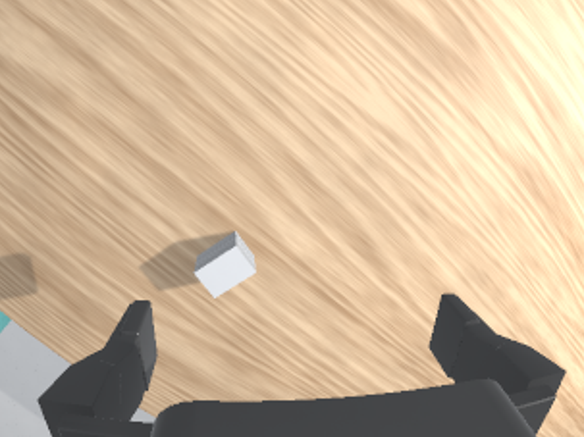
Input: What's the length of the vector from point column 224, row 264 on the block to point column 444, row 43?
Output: 21.5 centimeters
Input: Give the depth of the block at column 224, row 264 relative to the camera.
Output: 25.6 centimeters
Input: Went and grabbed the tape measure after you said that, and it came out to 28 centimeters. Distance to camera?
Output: 28 centimeters
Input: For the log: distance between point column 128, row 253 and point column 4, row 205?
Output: 11.3 centimeters
